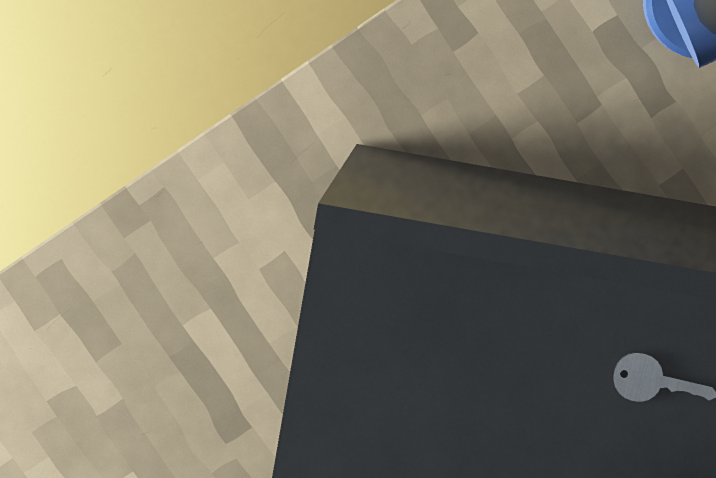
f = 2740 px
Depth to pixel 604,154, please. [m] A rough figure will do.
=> Seen from the camera, pixel 604,154 lies at a depth of 1.9 metres.
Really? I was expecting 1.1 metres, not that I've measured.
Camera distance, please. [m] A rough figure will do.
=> The distance from the camera to pixel 604,154 is 1.9 metres.
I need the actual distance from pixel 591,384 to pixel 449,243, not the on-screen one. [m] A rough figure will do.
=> Taking depth into account, pixel 591,384 and pixel 449,243 are 0.1 metres apart.
